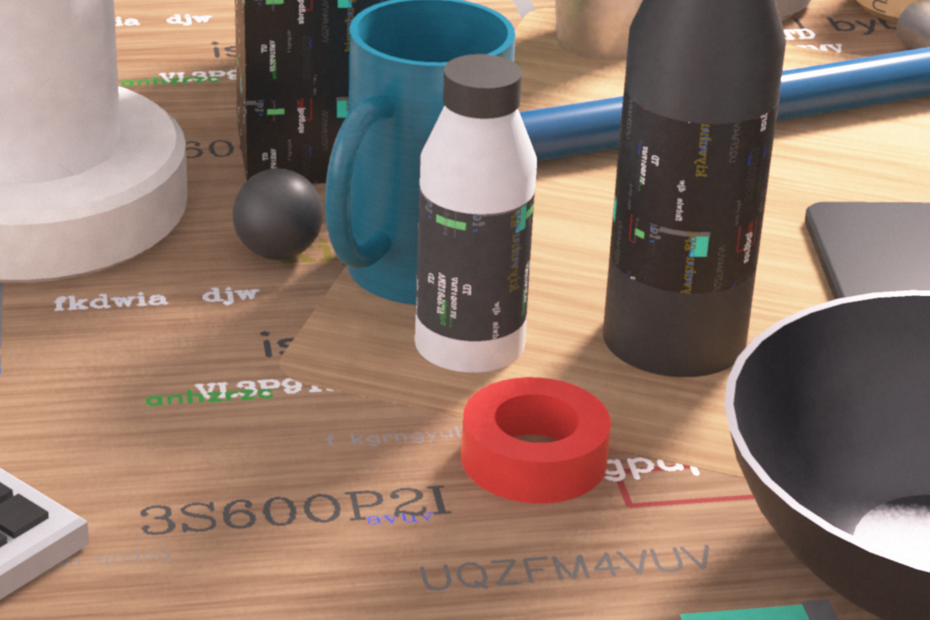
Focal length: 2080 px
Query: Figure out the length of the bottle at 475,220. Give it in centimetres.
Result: That's around 13 centimetres.
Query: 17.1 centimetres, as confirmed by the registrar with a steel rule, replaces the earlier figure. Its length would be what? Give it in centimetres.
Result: It's 17.1 centimetres long.
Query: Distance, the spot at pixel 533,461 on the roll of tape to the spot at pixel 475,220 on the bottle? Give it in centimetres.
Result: 13.5 centimetres
